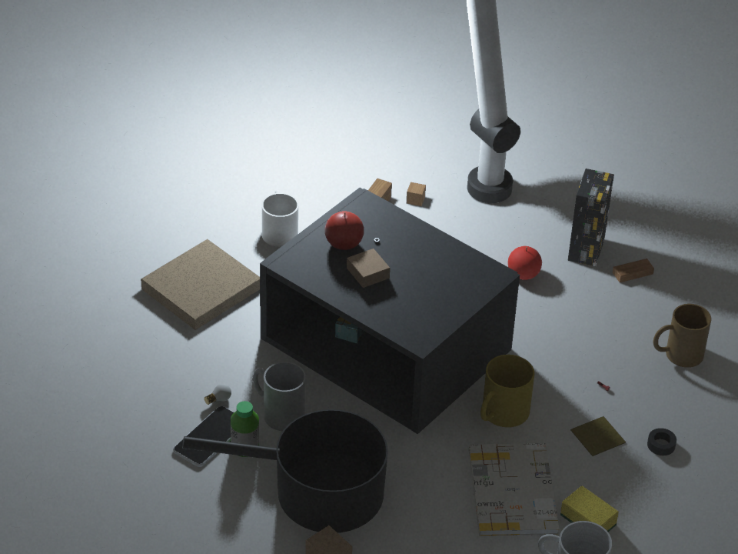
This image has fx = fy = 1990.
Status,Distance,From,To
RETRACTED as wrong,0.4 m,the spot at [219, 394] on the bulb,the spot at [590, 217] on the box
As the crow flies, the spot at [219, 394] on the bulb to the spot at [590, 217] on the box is 0.85 m.
